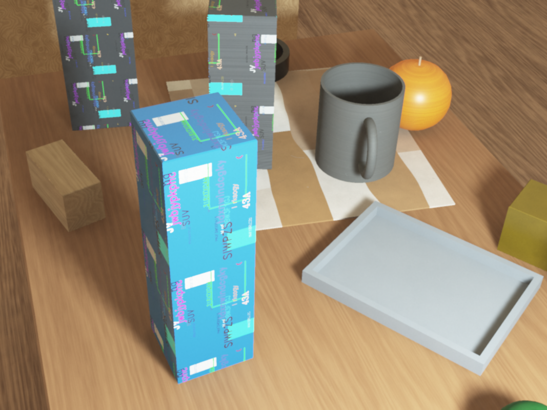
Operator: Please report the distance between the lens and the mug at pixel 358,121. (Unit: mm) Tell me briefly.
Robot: Roughly 793 millimeters.
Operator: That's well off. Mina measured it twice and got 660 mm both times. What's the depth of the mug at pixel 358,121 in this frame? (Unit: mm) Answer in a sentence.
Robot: The depth is 660 millimeters.
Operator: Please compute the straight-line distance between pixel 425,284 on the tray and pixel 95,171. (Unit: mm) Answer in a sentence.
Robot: I get 302 millimeters.
